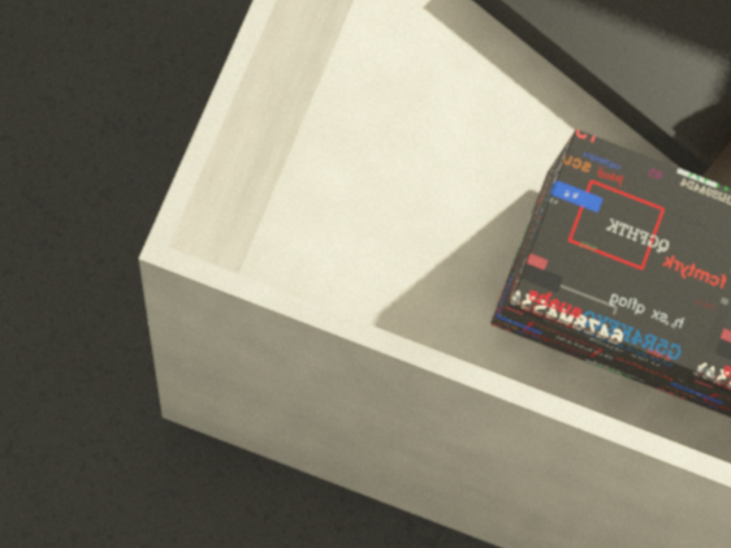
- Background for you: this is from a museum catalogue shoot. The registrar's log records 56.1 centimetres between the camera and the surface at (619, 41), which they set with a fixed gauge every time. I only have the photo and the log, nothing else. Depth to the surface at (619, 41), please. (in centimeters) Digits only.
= 56.1
